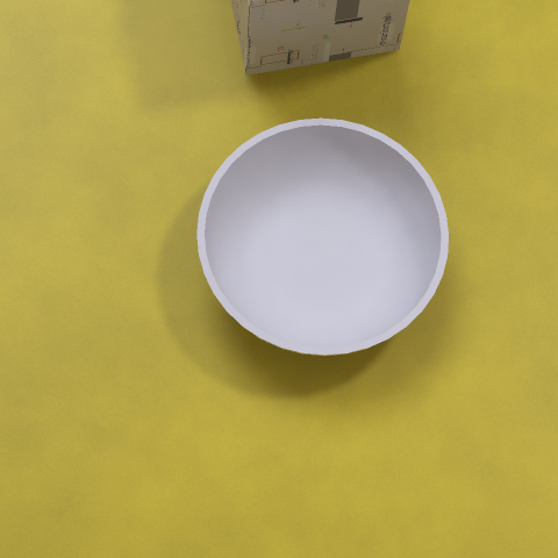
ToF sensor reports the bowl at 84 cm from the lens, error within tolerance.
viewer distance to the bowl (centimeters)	84
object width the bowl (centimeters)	9.2
